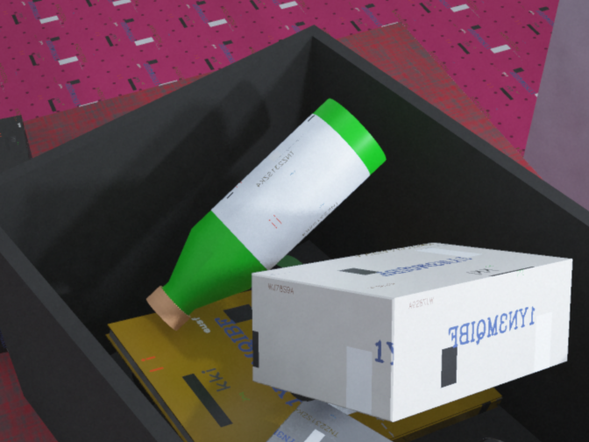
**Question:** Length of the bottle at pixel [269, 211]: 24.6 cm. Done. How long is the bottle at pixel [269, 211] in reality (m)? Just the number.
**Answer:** 0.246

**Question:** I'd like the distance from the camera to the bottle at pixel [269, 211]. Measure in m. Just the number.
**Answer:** 0.86

